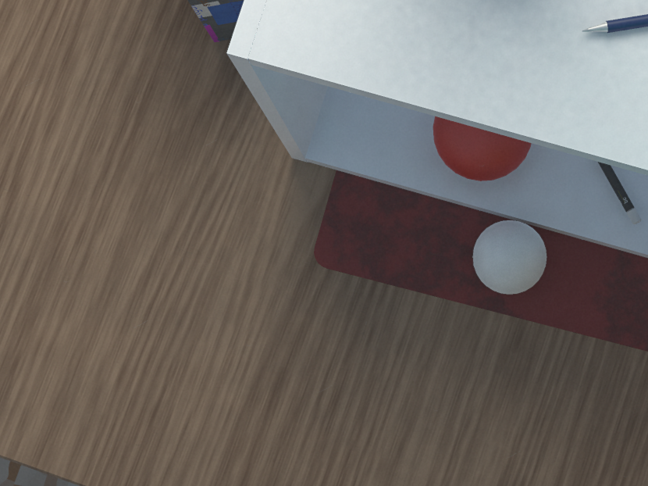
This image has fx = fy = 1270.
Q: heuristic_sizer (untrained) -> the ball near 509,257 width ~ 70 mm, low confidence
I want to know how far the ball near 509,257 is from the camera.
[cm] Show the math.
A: True span ≈ 5.6 cm
Opposite edges: (473, 257), (546, 257)
Span in the image = 546 - 473 = 73 px
Depth = focal length · true span / span in the image = 1270 · 5.6 / 73 = 97.4 cm
